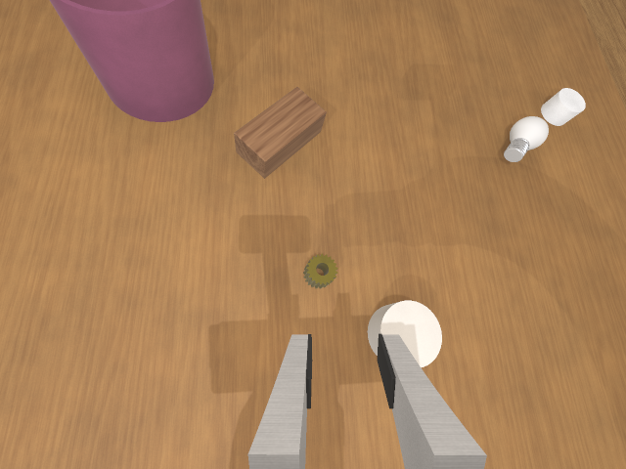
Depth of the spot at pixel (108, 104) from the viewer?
26.6cm
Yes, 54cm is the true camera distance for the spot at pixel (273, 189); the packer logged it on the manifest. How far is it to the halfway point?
27cm
